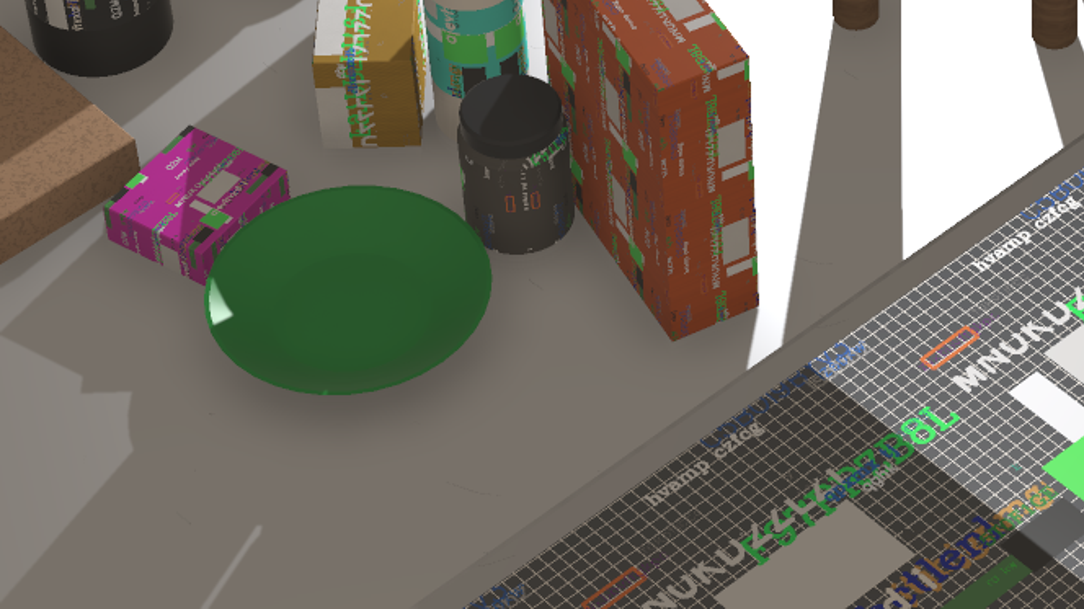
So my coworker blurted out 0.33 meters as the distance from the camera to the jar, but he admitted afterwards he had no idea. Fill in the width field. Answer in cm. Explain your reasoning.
Distance ≈ 247.0 cm
Opposite edges: (461, 169), (570, 158)
Span in pixels = √((570 - 461)² + (169 - 158)²) = 110 px
Focal length ≈ 4190 px
True span = distance × span in pixels / focal length = 247.0 × 110 / 4190 = 6.5 cm
